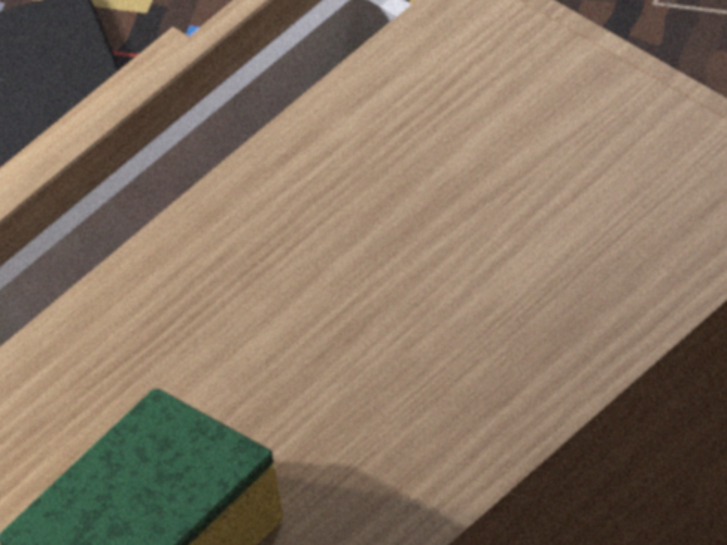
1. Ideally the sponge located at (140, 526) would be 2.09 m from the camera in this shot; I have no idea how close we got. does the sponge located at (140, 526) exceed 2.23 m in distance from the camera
Yes.
